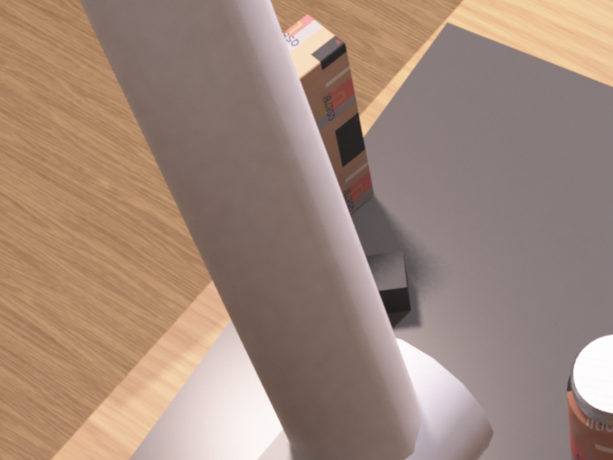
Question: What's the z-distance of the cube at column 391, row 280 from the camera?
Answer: ~1.4 m

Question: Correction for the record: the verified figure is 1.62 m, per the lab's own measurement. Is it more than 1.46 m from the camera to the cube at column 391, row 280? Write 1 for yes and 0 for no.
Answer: 1

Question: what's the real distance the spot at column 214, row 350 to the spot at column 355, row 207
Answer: ~0.18 m

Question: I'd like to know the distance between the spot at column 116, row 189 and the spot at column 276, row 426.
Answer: ~1.31 m

